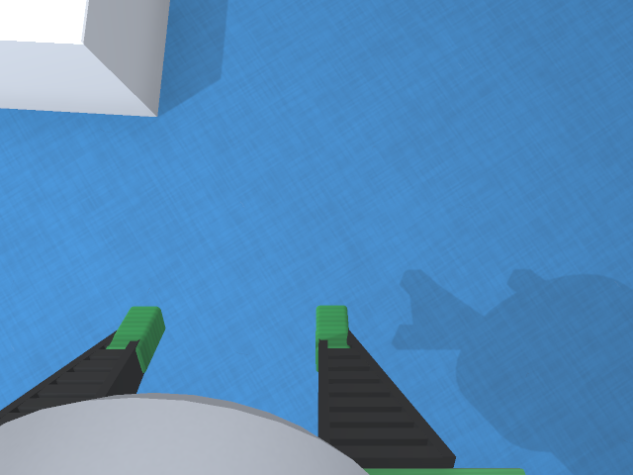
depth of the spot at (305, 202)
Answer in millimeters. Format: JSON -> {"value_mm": 299}
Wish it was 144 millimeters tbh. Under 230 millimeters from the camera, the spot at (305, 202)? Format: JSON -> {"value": false}
